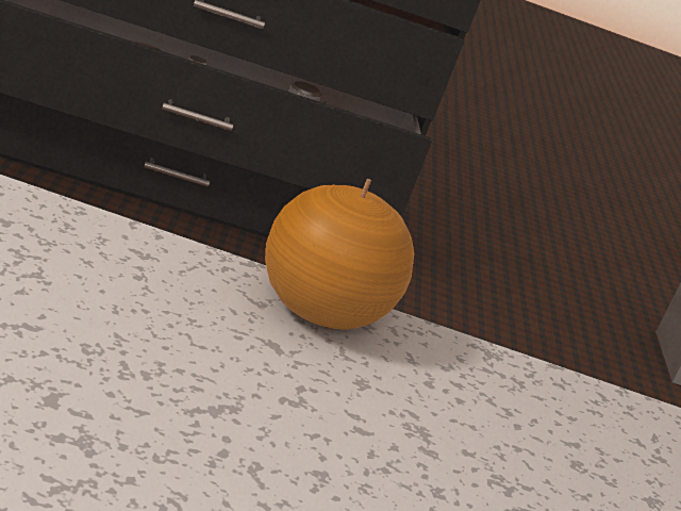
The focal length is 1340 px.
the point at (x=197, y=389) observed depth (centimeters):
63.2
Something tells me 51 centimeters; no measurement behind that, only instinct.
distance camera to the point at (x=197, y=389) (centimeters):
63.2
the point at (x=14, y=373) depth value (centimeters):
59.3
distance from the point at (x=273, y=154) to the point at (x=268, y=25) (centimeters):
20.7
